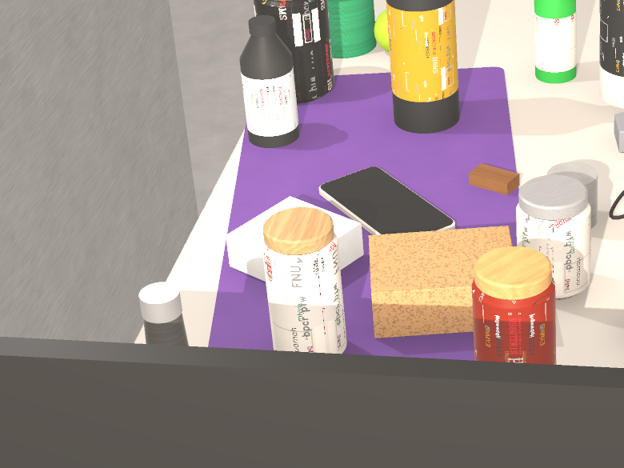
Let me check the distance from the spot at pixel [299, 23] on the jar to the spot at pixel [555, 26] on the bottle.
~30cm
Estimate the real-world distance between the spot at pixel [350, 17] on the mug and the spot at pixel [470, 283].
Looks like 63cm.
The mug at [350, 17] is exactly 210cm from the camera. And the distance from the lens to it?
It's 210cm away.
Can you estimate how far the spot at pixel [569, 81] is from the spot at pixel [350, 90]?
Straight line: 26cm.
